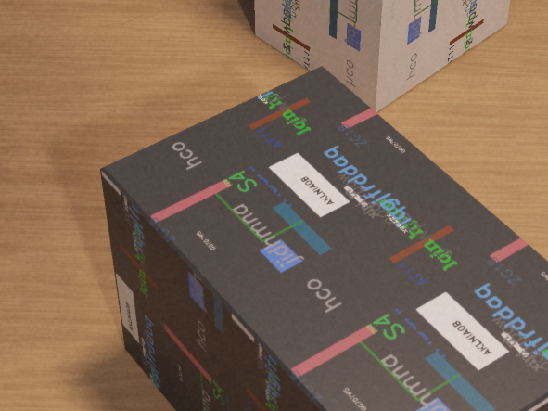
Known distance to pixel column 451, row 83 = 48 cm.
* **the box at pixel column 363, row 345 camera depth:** 30.2 cm
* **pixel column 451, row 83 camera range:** 48 cm
